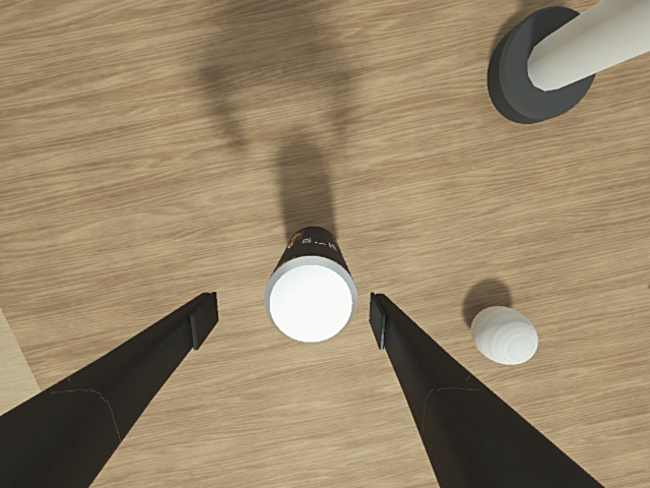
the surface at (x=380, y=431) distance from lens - 322 mm
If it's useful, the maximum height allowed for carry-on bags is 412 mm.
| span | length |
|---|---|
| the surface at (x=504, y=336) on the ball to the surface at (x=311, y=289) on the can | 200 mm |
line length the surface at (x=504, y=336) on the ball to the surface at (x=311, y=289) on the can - 200 mm
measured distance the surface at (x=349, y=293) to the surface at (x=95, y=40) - 291 mm
